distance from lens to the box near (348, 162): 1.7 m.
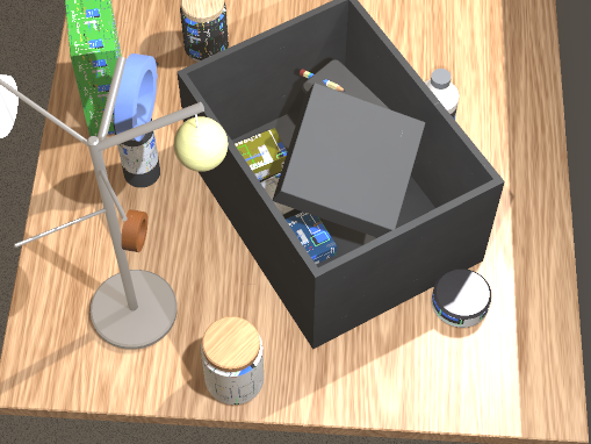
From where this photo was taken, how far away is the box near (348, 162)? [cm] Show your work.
Distance from the camera = 170.0 cm, as given
There's nothing to calculate: the depth is 170.0 cm.
